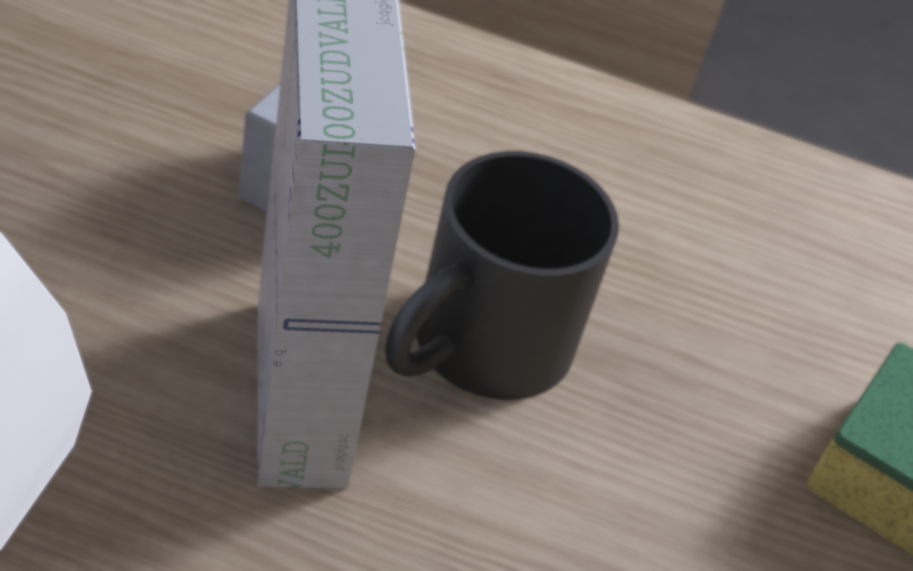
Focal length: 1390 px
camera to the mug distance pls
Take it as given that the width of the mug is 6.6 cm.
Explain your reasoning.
Actual size = 6.6 cm, as given
Edges: (431, 249), (592, 308)
Apparent size = √((592 - 431)² + (308 - 249)²) = 171 px
Depth = focal length × actual size / apparent size = 1390 × 6.6 / 171 = 53.6 cm
